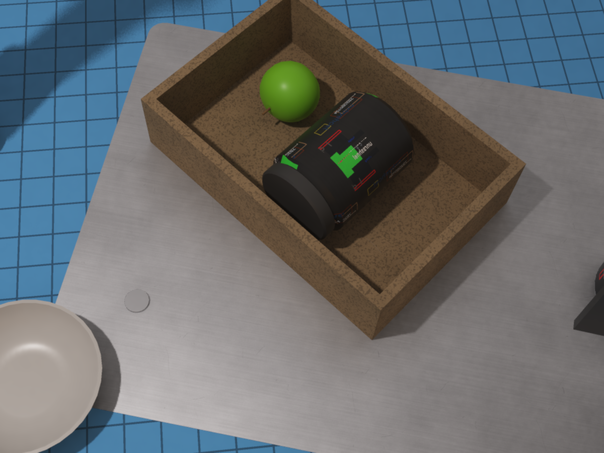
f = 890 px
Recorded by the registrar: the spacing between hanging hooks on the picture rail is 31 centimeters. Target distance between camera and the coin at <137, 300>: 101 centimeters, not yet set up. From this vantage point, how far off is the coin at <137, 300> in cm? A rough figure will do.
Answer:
82 centimeters
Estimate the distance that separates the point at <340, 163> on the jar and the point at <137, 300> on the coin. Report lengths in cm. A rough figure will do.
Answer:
22 centimeters
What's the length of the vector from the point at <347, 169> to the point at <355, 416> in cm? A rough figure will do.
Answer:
22 centimeters
